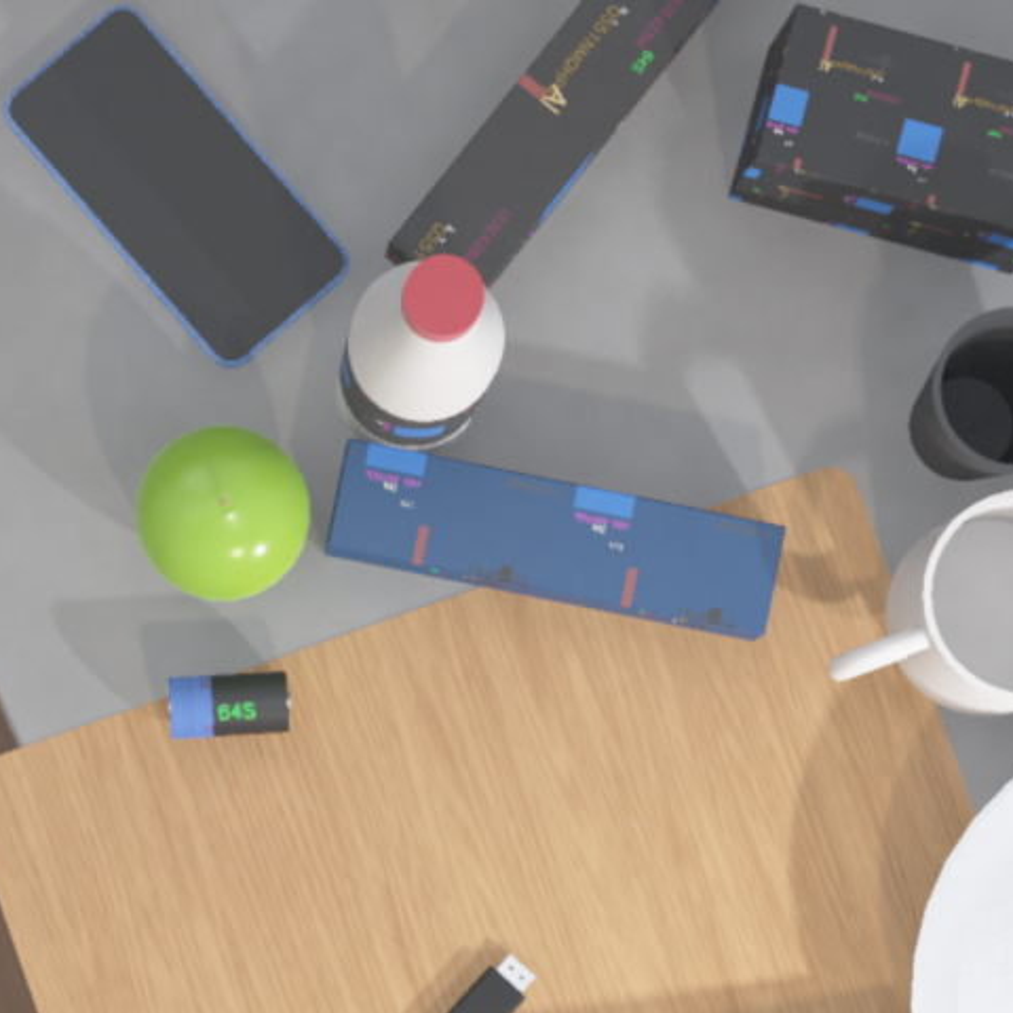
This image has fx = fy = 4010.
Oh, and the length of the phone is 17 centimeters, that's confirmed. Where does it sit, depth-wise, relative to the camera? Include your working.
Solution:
Physical size ~ 17.0 cm, as given
Edges: (59, 51), (294, 322)
Size in the image = sqrt((294 - 59)**2 + (322 - 51)**2) = 359 px
Depth = focal length * physical size / size in the image = 4010 * 17.0 / 359 = 189.9 cm
